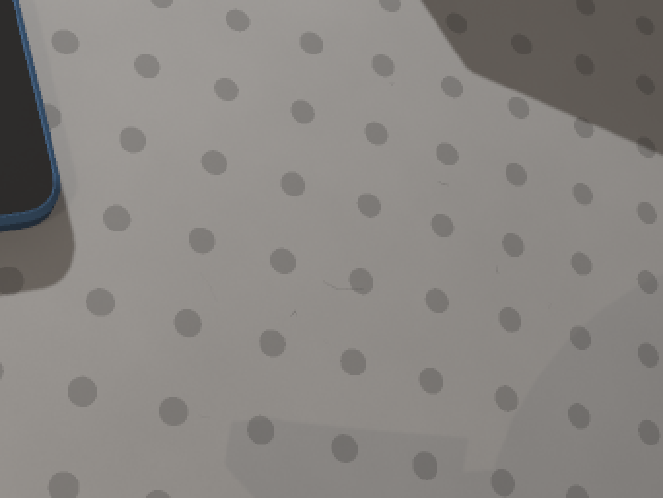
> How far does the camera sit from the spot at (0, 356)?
It's about 245mm away.
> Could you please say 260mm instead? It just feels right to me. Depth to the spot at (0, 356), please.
245mm or so.
